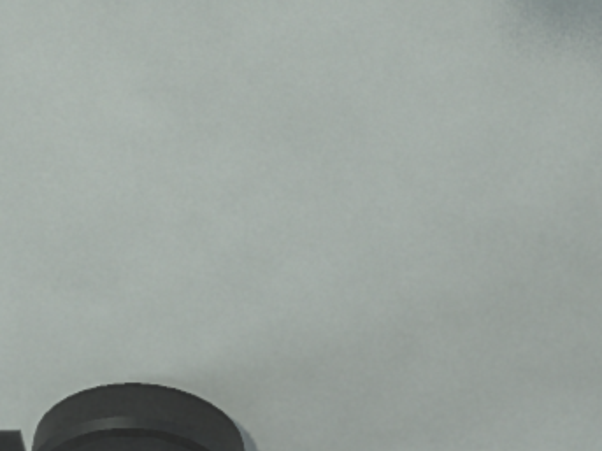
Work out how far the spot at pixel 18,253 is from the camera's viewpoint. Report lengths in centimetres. It's roughly 40.8 centimetres from the lens.
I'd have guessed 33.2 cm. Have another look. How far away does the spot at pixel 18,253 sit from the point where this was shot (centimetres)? The spot at pixel 18,253 sits about 40.8 centimetres away.
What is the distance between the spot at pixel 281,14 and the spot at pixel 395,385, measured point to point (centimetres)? Roughly 18 centimetres in a straight line.
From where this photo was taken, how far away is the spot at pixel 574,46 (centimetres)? Roughly 35.5 centimetres from the viewpoint.
